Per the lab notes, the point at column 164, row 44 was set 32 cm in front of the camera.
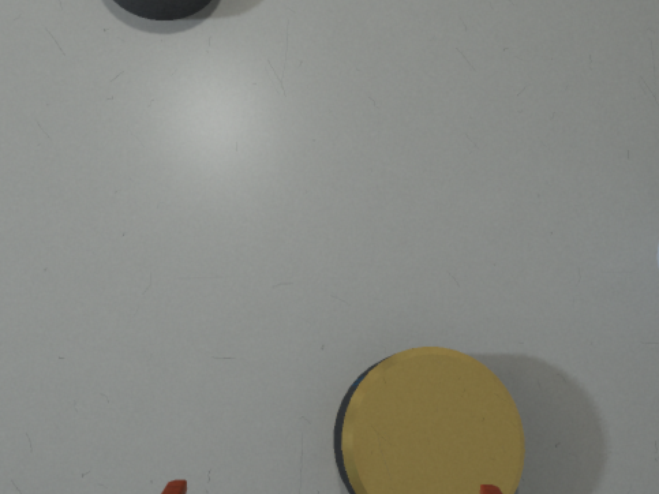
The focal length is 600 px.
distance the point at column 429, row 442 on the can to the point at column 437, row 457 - 0.7 cm.
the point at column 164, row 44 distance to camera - 32 cm.
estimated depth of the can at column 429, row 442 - 24.8 cm.
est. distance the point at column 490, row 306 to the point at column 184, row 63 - 20.2 cm.
